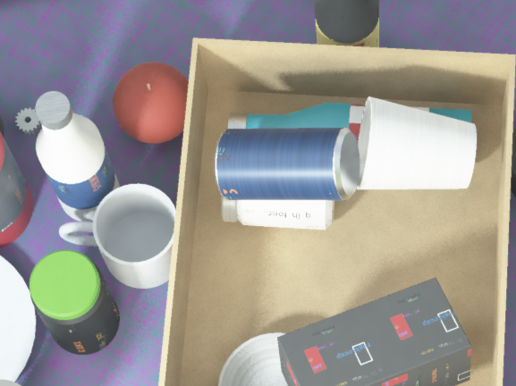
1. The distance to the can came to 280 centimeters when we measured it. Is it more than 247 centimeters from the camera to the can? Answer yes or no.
yes
